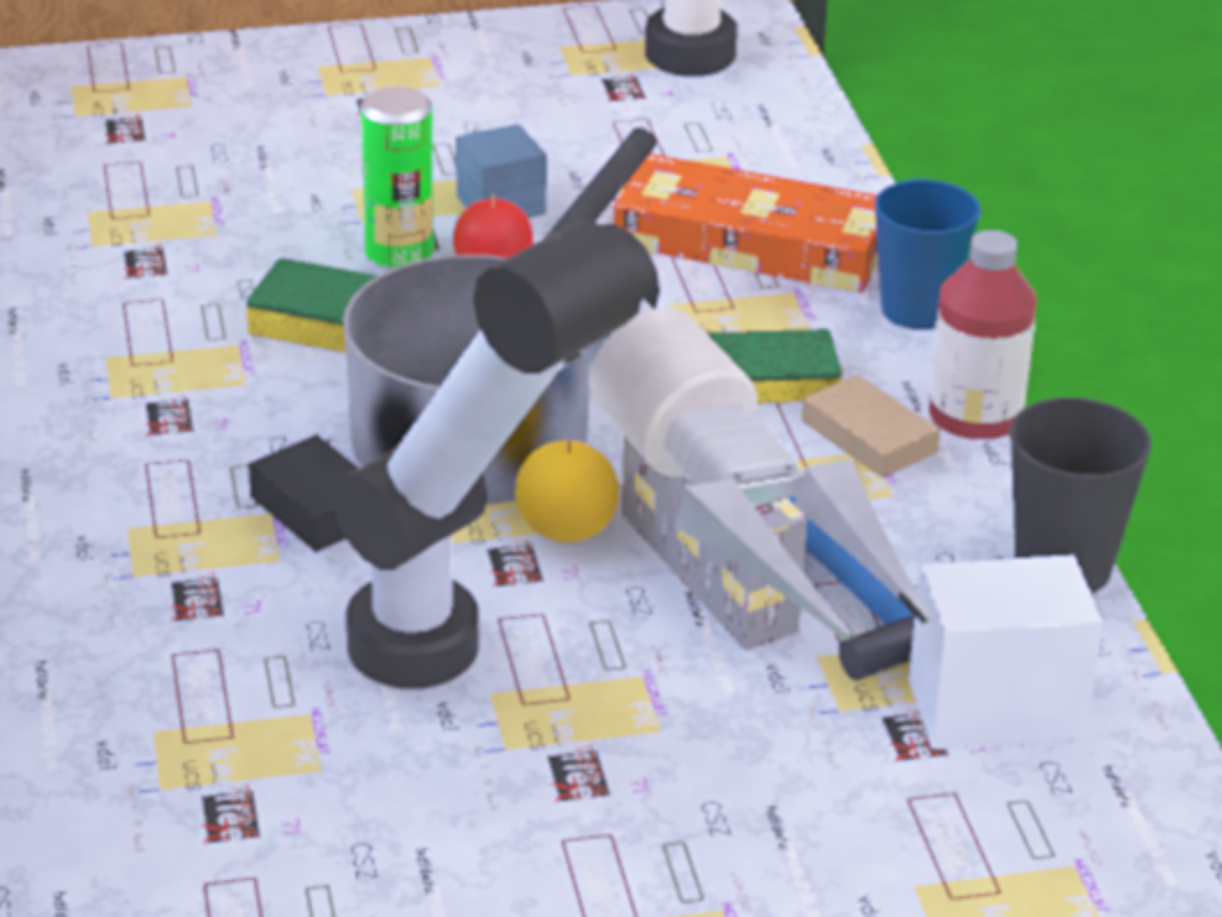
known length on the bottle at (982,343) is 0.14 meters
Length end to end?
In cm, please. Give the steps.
True size = 14.0 cm (given)
Answer: 14.0 cm
